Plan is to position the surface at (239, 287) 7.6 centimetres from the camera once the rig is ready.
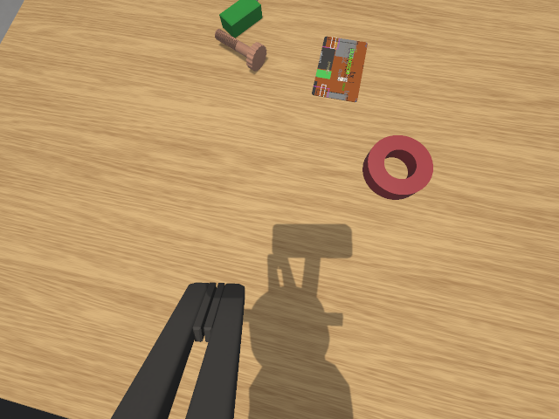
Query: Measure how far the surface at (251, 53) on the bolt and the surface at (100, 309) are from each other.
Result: 31.4 centimetres
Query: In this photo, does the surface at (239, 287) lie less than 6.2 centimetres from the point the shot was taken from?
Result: No
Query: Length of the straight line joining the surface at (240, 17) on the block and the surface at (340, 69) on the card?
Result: 13.6 centimetres
